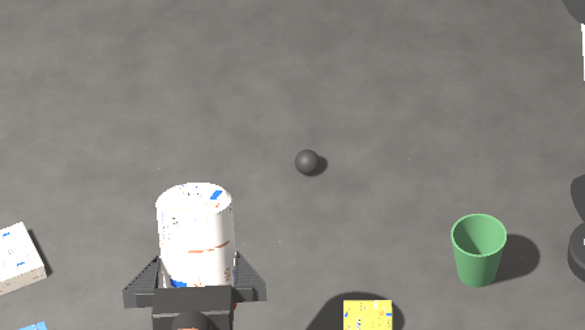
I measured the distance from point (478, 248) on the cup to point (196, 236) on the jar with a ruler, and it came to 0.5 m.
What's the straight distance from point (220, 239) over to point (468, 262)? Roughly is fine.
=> 0.4 m
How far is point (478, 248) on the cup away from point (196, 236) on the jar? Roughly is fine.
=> 0.5 m
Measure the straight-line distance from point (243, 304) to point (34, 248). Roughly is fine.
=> 0.3 m
